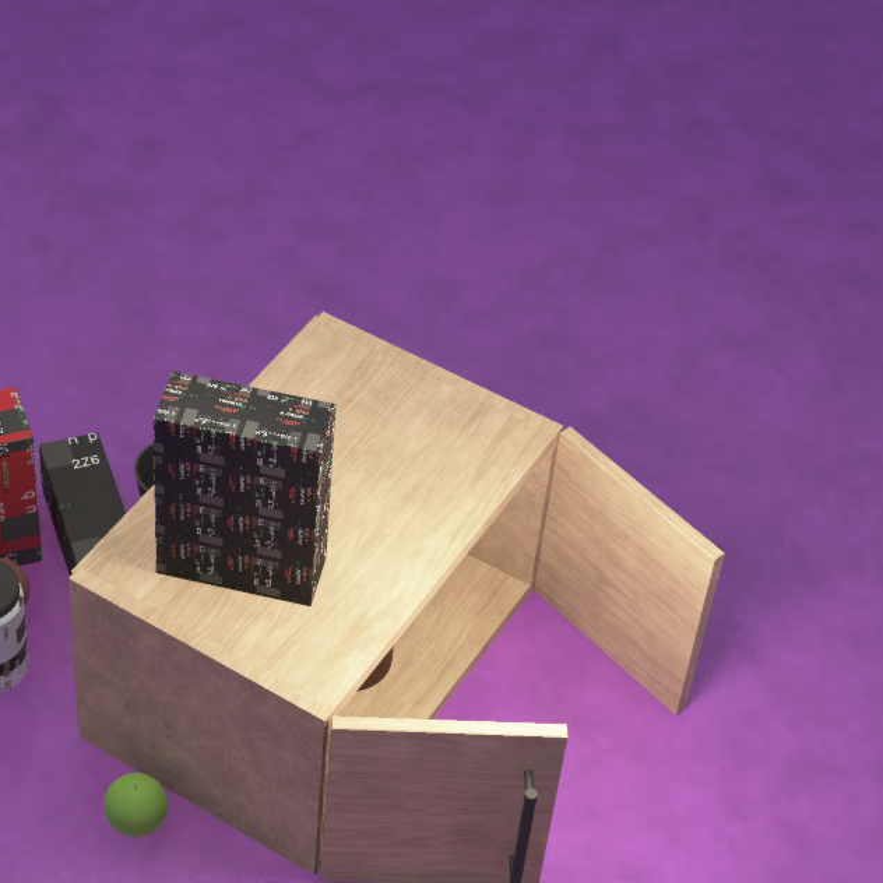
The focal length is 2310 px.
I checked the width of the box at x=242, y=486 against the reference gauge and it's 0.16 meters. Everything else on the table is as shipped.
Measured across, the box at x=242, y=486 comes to 0.16 meters.
